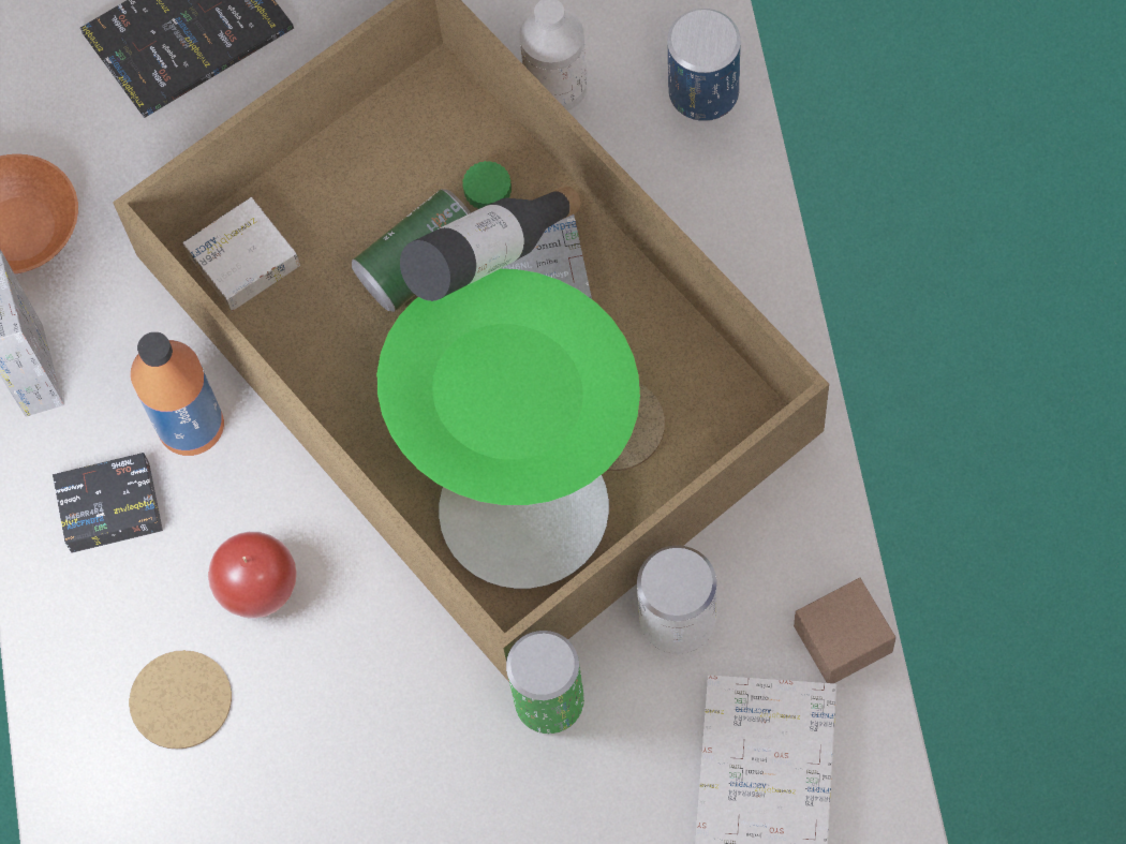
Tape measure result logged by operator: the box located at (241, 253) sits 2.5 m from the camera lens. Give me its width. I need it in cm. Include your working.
Distance ~ 250.0 cm (your figure)
Edge pixels: (206, 277), (276, 230)
Size in the image = sqrt((276 - 206)**2 + (277 - 230)**2) = 84 px
Focal length ~ 2650 px
Real size = distance * size in the image / focal length = 250.0 * 84 / 2650 = 7.9 cm
